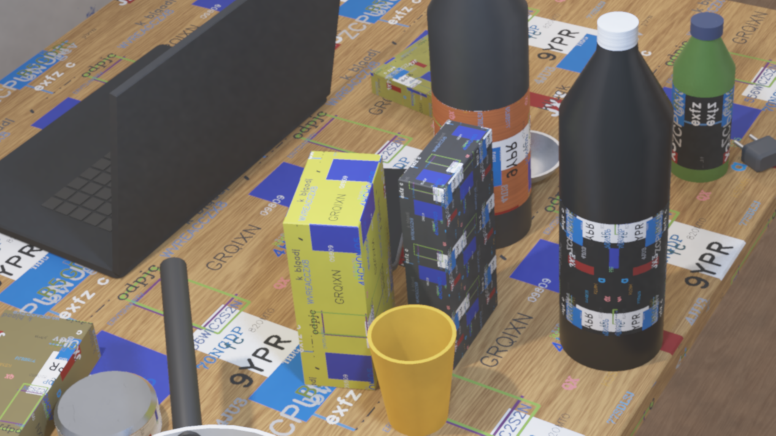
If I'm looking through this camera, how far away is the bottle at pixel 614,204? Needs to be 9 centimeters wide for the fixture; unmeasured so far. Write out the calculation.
Physical span ≈ 8.6 cm
Endpoints: (559, 191), (670, 191)
Apparent span = 670 - 559 = 111 px
Focal length ≈ 1530 px
Depth = focal length · physical span / apparent span = 1530 · 8.6 / 111 = 118.5 cm
